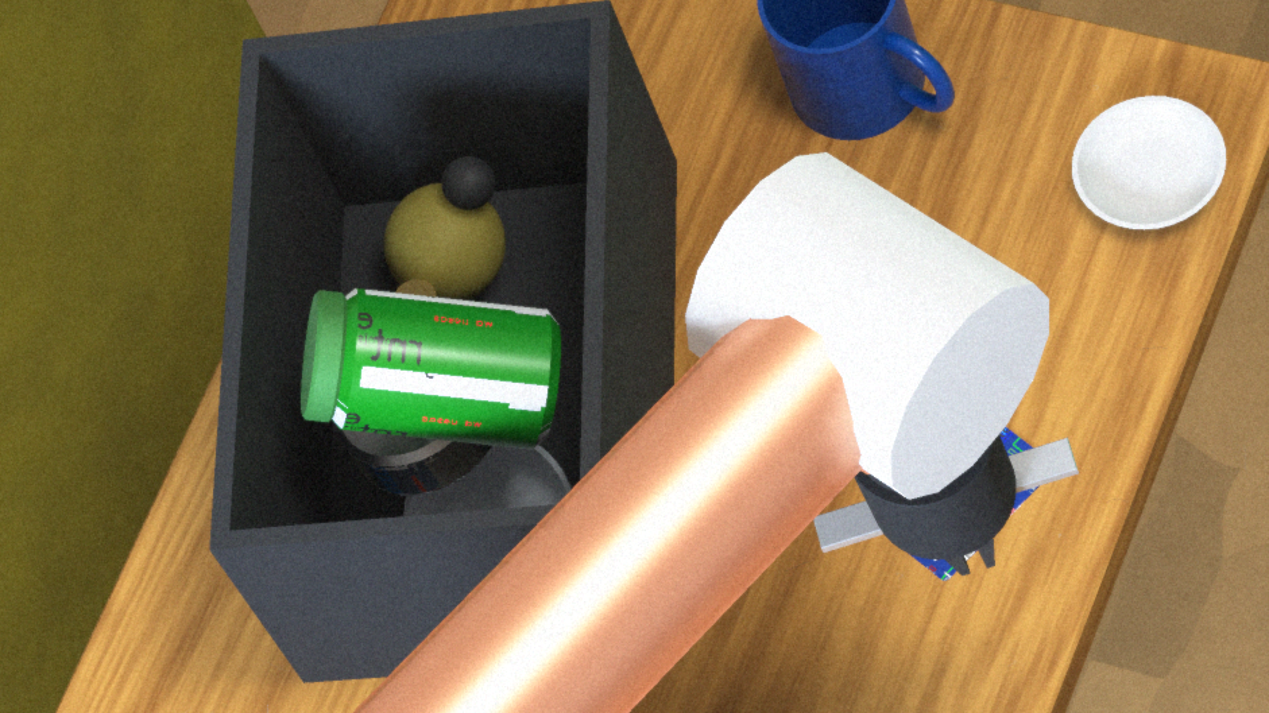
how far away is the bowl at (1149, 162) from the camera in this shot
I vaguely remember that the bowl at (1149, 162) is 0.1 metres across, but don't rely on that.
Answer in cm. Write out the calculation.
Real size ≈ 8.0 cm
Edge pixels: (1072, 162), (1225, 162)
Apparent size = 1225 − 1072 = 153 px
Focal length ≈ 4420 px
Depth = focal length × real size / apparent size = 4420 × 8.0 / 153 = 231.1 cm
